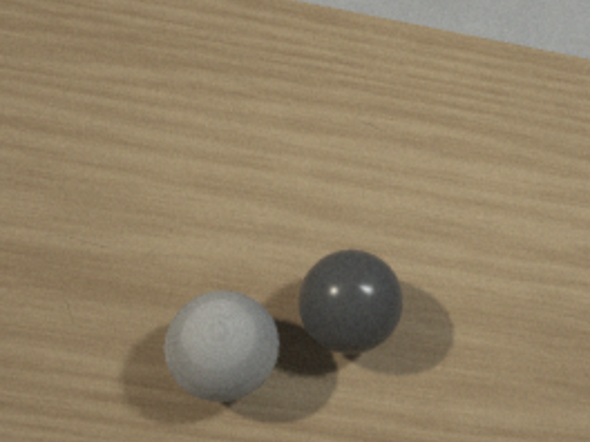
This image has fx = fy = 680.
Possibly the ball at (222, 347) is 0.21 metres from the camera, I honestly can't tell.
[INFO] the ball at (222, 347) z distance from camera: 0.25 metres
